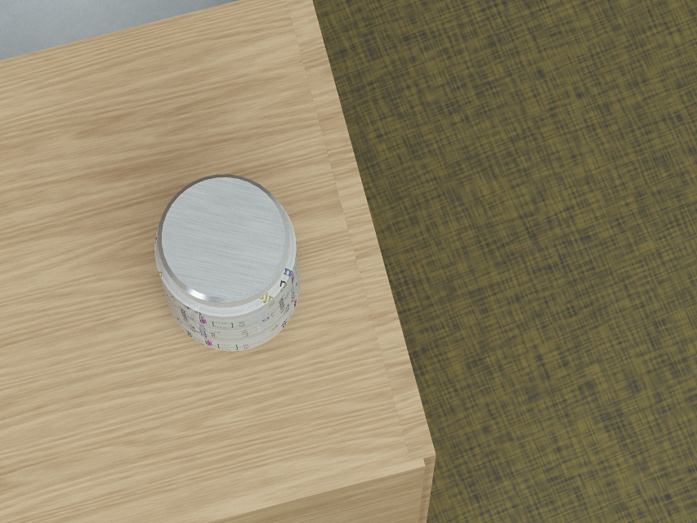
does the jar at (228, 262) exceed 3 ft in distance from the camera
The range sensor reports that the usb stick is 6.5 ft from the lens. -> Yes.
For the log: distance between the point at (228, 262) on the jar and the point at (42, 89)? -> 0.6 ft.
